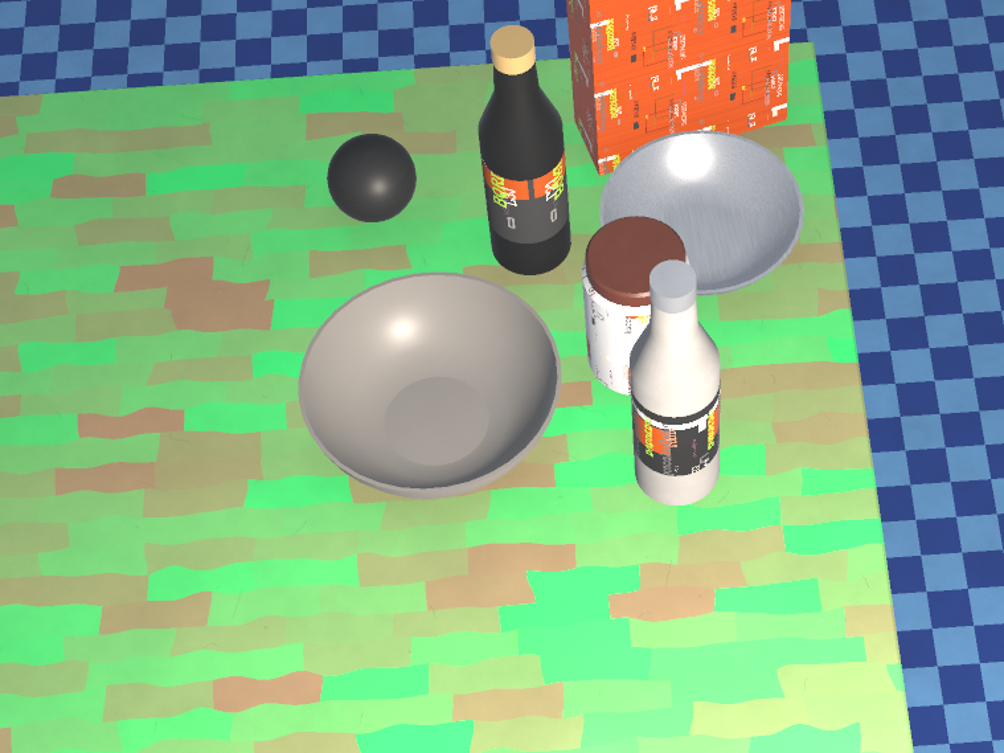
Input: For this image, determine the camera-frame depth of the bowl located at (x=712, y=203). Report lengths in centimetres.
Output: Around 199 cm
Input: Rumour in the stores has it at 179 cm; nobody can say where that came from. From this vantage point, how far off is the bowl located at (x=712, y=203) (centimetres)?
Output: Around 199 cm
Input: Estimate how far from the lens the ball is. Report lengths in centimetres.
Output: Around 194 cm
